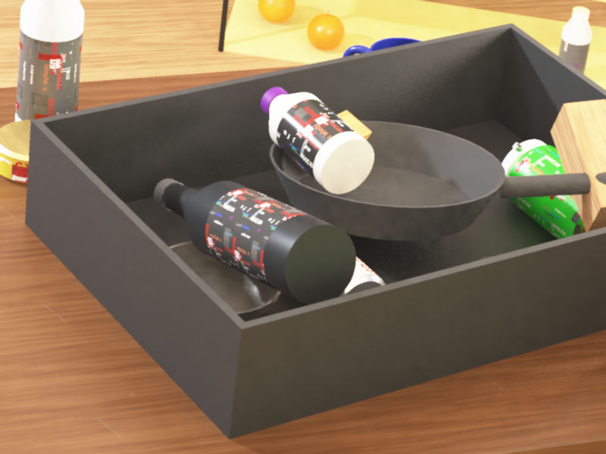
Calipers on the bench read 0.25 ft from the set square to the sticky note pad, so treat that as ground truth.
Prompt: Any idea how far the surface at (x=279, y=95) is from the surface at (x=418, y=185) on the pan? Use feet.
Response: About 0.6 ft

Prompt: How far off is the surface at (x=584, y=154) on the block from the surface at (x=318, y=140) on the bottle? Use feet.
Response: About 0.9 ft

